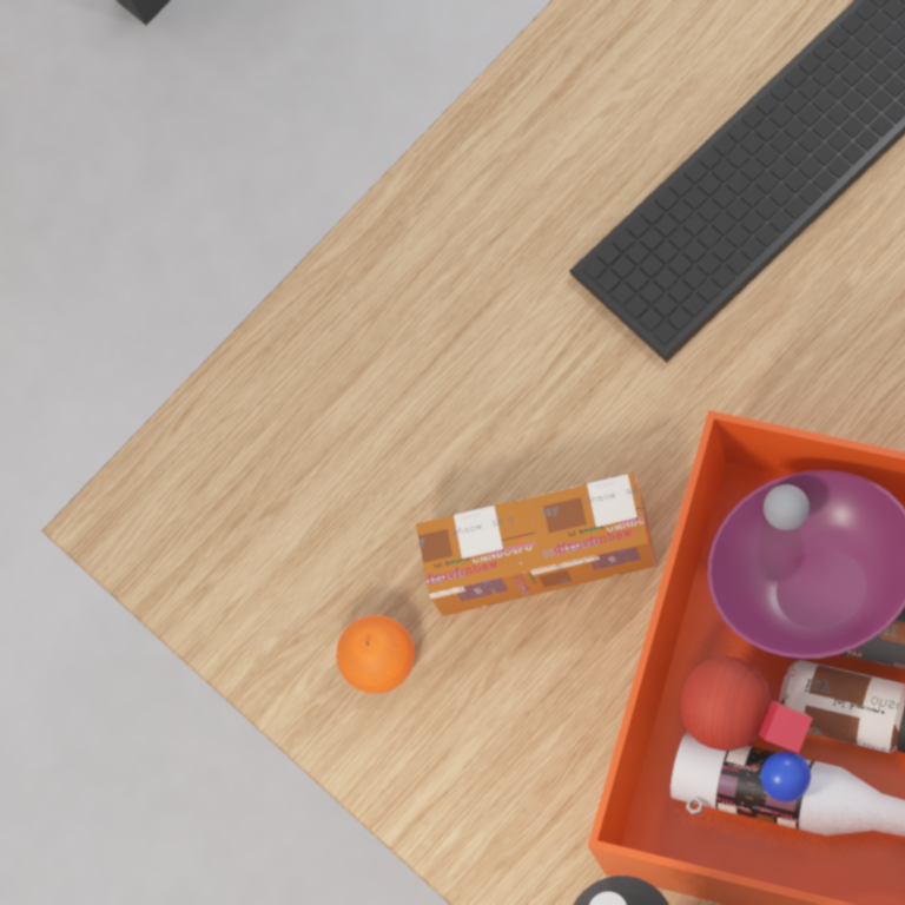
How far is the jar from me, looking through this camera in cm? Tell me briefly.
Somewhere near 267 centimetres.
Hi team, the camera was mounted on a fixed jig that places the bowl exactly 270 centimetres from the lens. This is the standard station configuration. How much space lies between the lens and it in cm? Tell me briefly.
270 centimetres.
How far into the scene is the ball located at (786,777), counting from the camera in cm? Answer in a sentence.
The depth is 259 centimetres.
